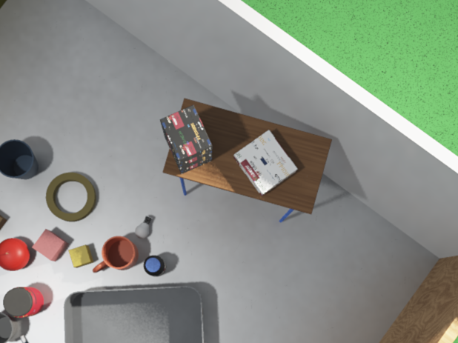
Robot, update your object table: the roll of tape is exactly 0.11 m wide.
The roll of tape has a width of 0.11 m.
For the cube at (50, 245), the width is 0.06 m.
